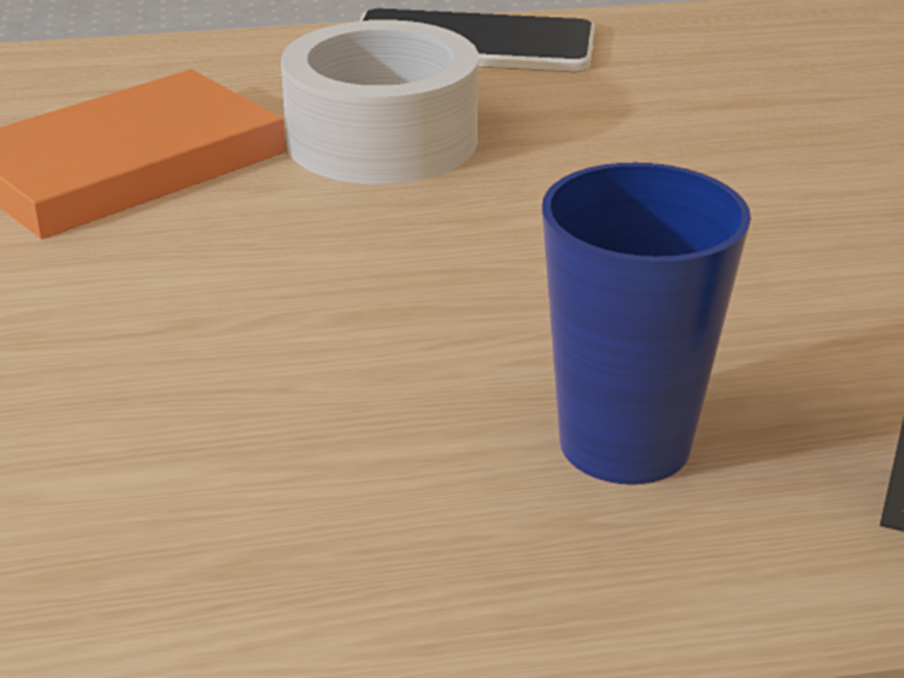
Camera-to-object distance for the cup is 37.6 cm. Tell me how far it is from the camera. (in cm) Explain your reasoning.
Depth = 37.6 cm (your figure)
There's nothing to calculate: the depth is 37.6 cm.
